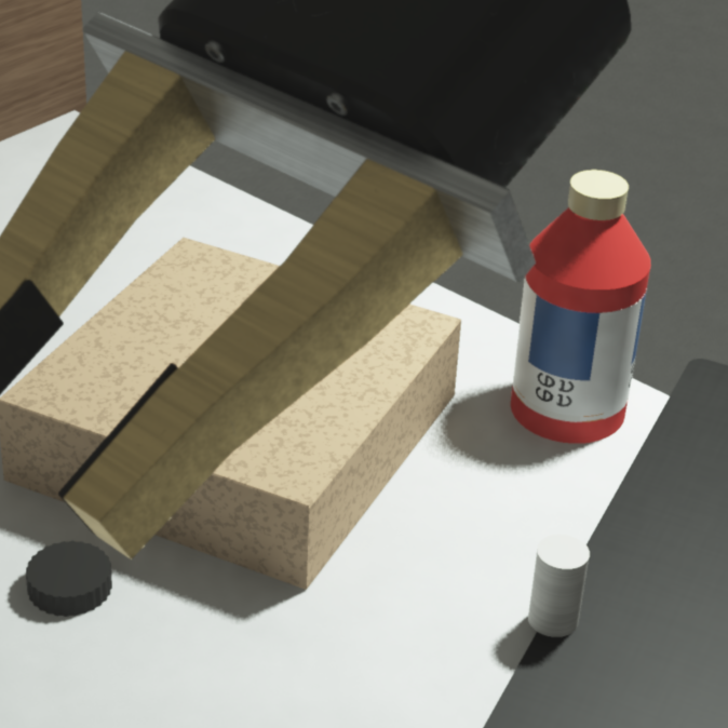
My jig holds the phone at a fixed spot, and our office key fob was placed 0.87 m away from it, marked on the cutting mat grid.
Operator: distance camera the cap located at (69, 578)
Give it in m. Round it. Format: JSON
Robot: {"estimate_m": 0.84}
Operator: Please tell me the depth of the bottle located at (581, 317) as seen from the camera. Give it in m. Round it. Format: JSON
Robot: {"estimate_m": 0.92}
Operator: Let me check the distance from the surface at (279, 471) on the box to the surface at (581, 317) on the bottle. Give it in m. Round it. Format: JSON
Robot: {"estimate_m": 0.19}
